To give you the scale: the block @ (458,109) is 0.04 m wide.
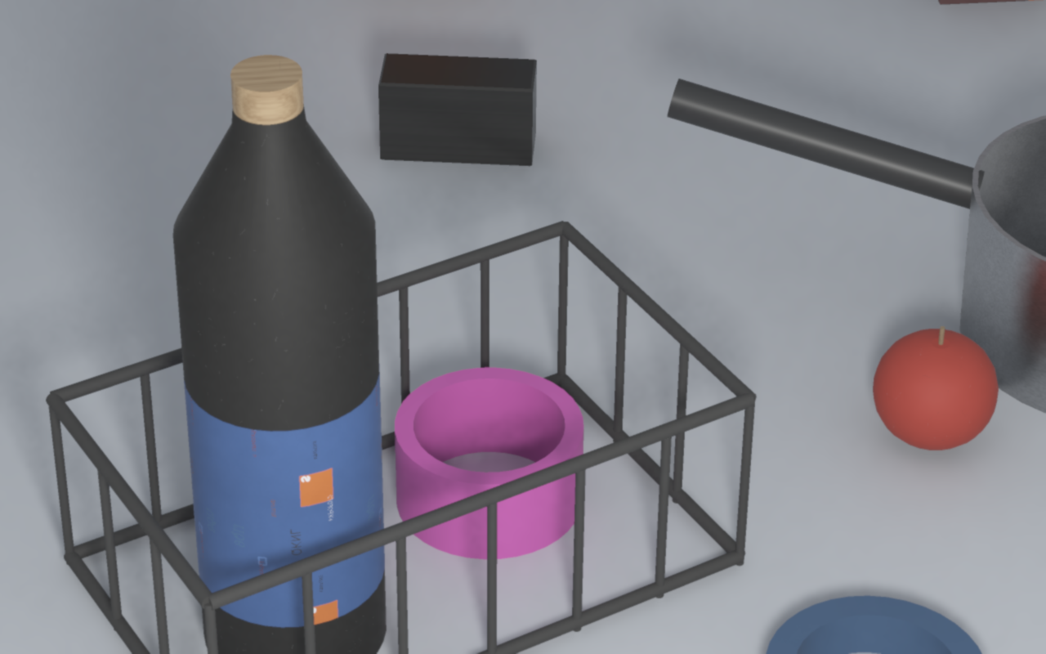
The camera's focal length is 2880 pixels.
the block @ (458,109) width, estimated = 0.04 m.
